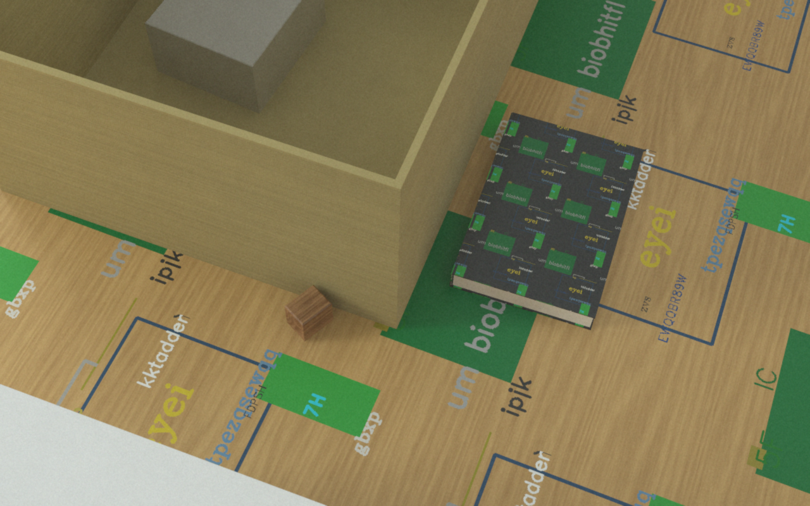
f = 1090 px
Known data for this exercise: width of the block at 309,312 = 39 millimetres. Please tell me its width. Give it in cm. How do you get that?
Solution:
Real span ~ 3.9 cm, as given
No estimate is needed, so the answer is 3.9 cm.
